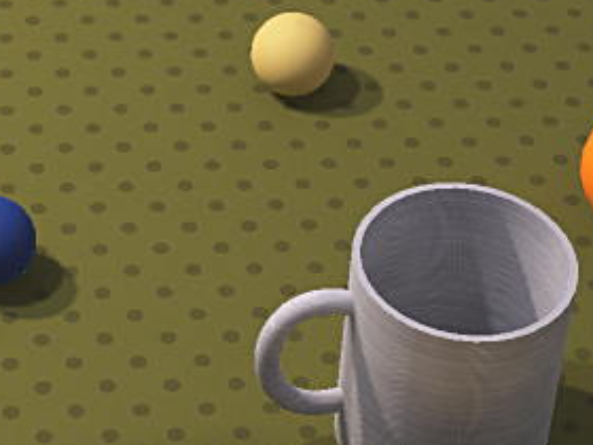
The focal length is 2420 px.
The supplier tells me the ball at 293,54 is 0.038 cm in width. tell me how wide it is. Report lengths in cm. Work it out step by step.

0.038 cm can't be right, so I'll go by the picture.
Distance ~ 114.2 cm
Opposite edges: (253, 54), (333, 54)
Apparent span = 333 - 253 = 80 px
Real span = distance * apparent span / focal length = 114.2 * 80 / 2420 = 3.8 cm
